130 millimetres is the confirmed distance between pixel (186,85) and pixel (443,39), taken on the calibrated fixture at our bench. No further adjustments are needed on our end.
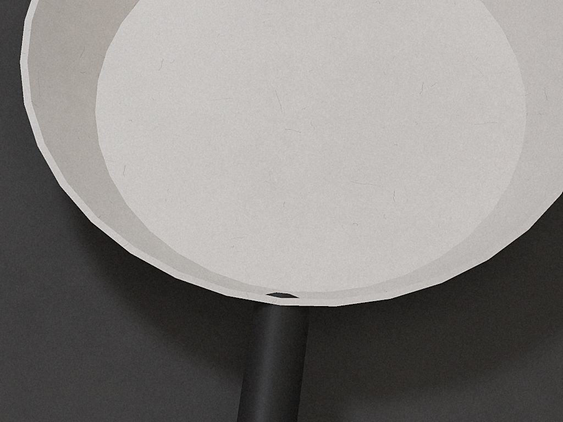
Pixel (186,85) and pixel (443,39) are 130 millimetres apart.
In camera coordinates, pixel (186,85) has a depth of 867 millimetres.
